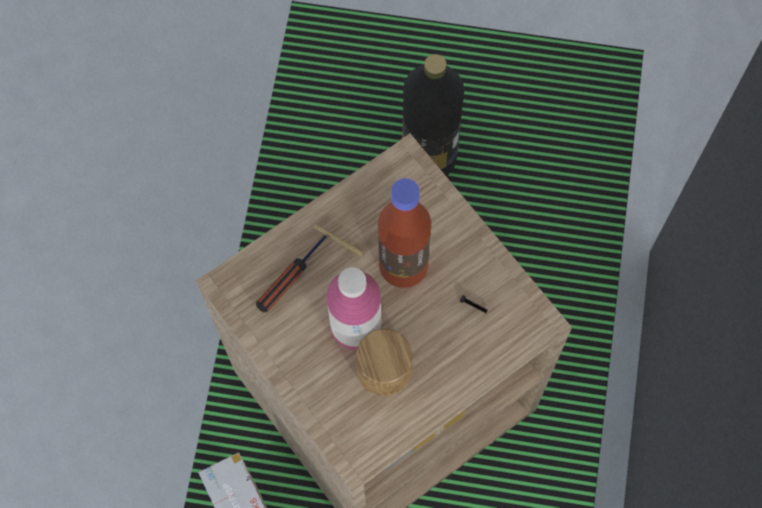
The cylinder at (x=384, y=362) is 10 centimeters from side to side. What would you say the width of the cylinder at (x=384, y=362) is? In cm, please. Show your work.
Real span = 10.0 cm, as given
No estimate is needed, so the answer is 10.0 cm.
